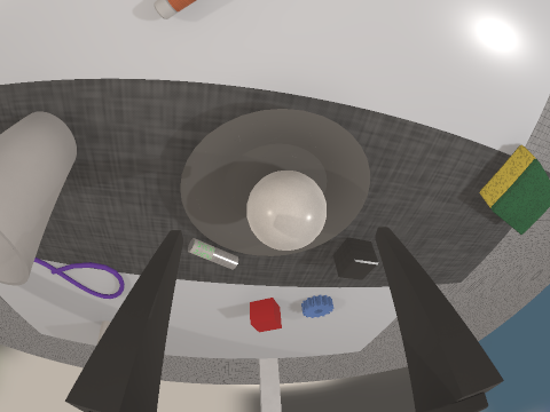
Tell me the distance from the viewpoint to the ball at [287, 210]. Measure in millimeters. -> 178 millimetres
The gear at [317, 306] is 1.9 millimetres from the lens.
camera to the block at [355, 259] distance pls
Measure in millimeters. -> 265 millimetres
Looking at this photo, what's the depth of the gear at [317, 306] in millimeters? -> Roughly 357 millimetres. The 1.9 millimetres figure must have the wrong number or unit.
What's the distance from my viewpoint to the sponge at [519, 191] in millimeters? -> 221 millimetres
